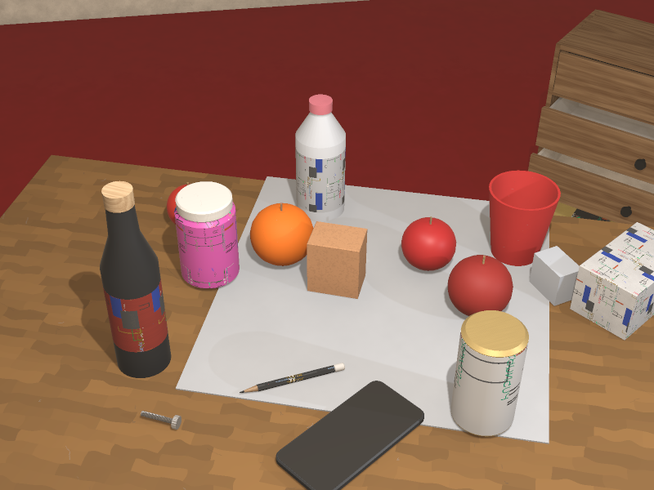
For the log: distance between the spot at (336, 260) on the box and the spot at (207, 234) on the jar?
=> My estimate is 154mm.
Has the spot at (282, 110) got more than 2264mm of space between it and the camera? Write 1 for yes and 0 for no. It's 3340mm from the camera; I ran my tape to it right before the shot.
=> 1
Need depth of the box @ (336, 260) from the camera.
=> It's 1102mm away.
